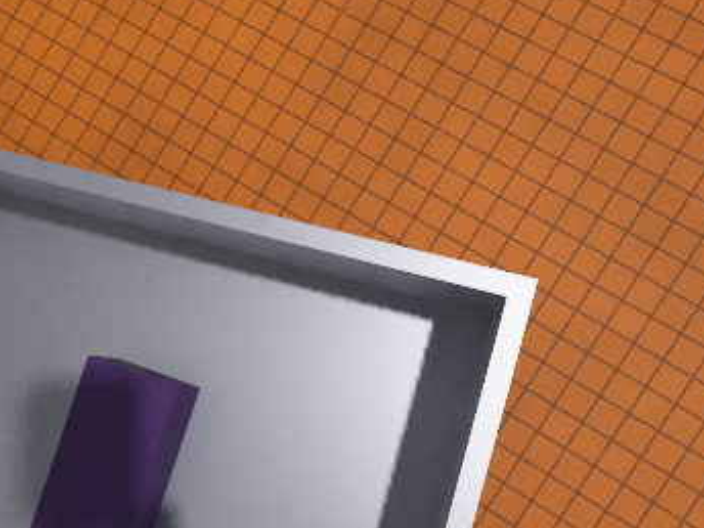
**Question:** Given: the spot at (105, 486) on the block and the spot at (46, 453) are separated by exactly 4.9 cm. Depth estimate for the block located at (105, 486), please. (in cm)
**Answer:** 33.7 cm

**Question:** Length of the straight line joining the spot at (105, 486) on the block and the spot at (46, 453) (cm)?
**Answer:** 4.9 cm

